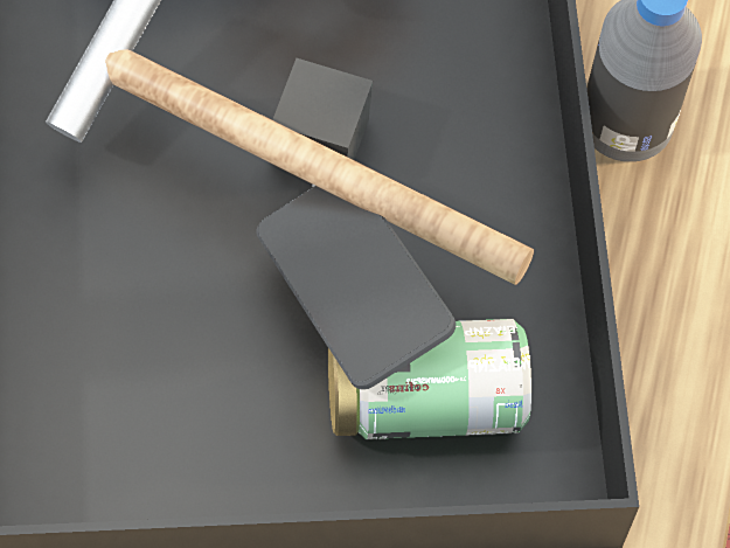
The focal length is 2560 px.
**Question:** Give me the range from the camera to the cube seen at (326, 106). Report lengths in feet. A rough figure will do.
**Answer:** The depth is 5 ft.

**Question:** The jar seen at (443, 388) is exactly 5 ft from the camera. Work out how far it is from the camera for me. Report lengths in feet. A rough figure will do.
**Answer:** I'll go with the given 5 ft.

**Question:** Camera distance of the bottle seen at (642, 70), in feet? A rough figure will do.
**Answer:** 5 ft.

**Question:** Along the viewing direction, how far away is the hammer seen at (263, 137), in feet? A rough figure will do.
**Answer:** It's 5 ft away.

